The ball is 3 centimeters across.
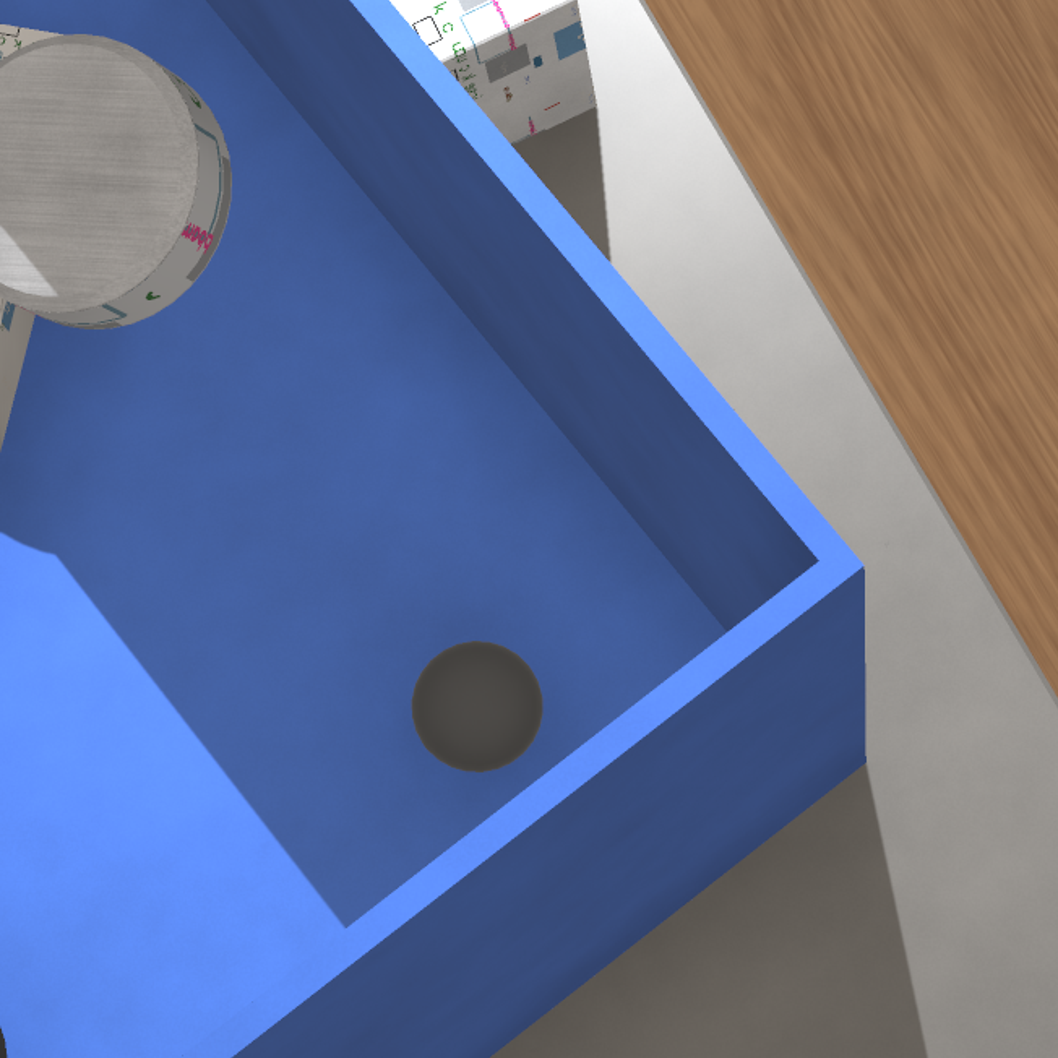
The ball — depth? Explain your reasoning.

Physical size = 3.0 cm, as given
Opposite edges: (431, 660), (523, 752)
Size in the image = √((523 - 431)² + (752 - 660)²) = 130 px
Focal length ≈ 3590 px
Distance = focal length × physical size / size in the image = 3590 × 3.0 / 130 = 82.8 cm
